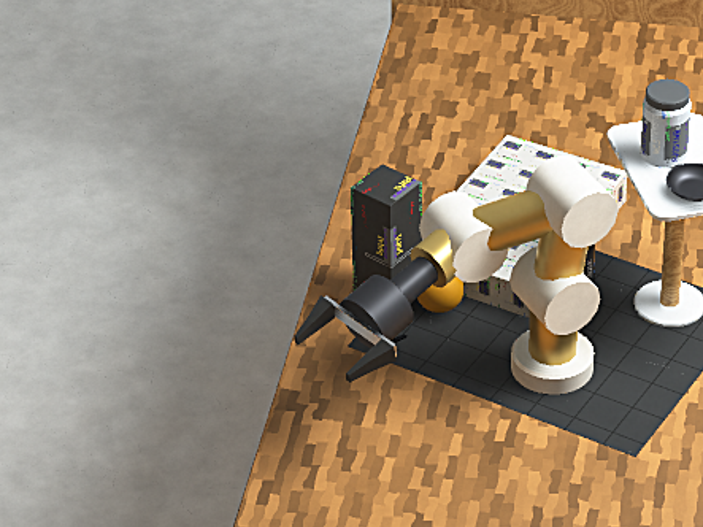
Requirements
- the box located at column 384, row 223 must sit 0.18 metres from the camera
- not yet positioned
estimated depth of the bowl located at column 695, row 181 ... 3.42 metres.
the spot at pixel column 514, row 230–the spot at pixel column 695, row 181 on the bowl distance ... 0.27 metres.
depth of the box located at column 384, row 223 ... 3.51 metres.
